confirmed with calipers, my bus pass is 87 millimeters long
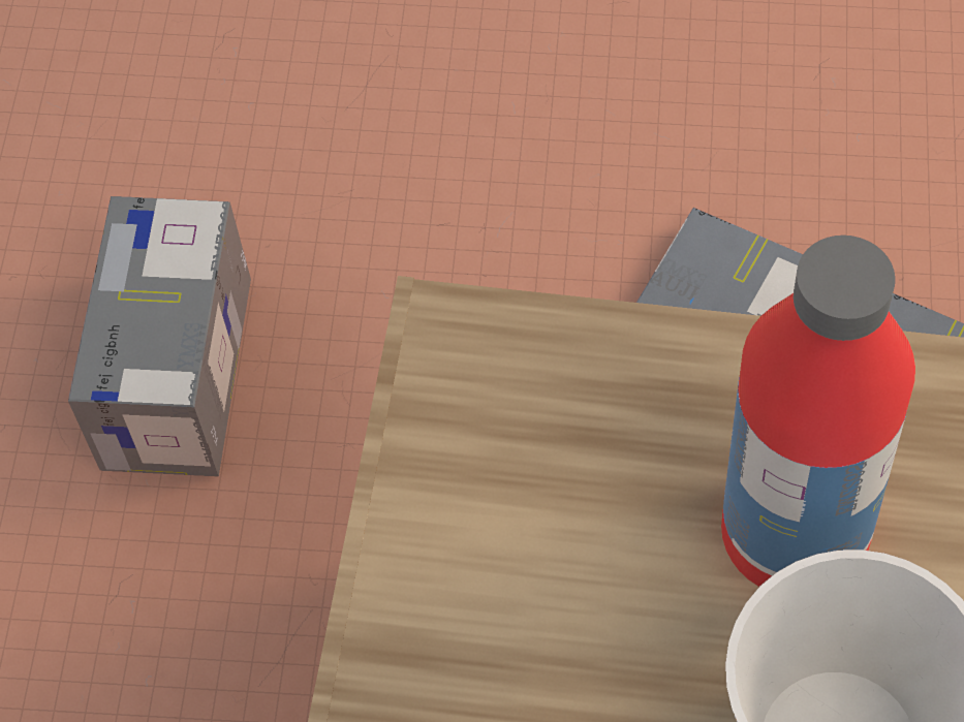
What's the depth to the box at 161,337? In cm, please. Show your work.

True size ≈ 14.3 cm
Edge pixels: (137, 472), (182, 200)
Size in the image = √((182 - 137)² + (472 - 200)²) = 276 px
Focal length ≈ 2090 px
Distance from the camera = focal length × true size / size in the image = 2090 × 14.3 / 276 = 108.3 cm
